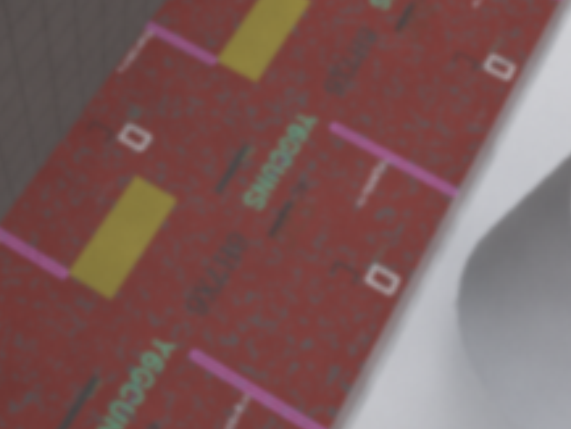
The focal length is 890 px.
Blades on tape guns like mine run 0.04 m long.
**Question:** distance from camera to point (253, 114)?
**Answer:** 1.016 m

